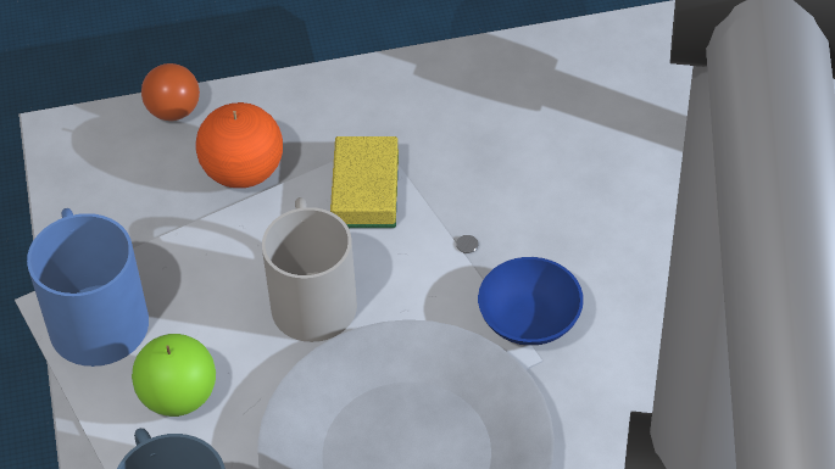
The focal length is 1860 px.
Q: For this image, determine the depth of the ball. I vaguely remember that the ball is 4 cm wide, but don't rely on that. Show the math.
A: True size ≈ 5.5 cm
Endpoints: (142, 91), (199, 91)
Apparent size = 199 - 142 = 57 px
Distance = focal length × true size / apparent size = 1860 × 5.5 / 57 = 179.5 cm
